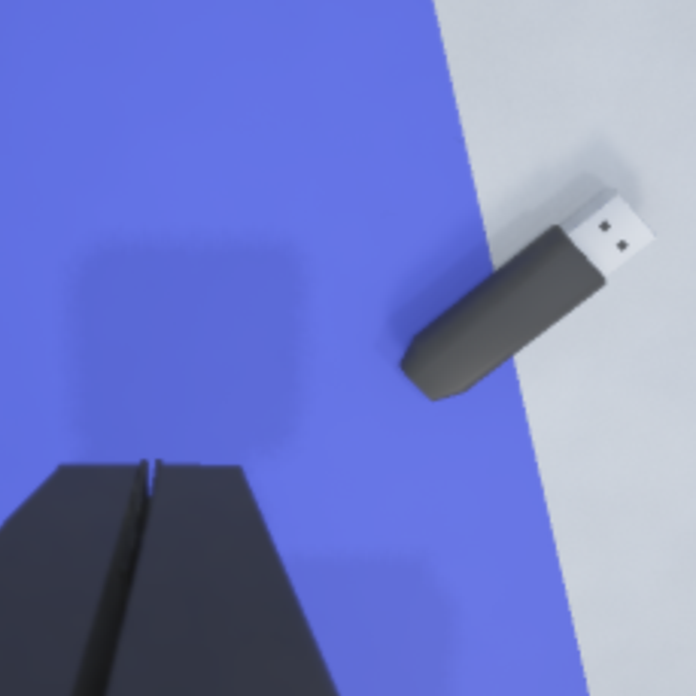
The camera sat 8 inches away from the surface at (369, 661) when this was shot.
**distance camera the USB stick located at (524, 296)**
Approx. 6.2 inches

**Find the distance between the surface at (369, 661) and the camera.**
8 inches

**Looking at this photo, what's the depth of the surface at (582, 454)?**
Approx. 7.2 inches

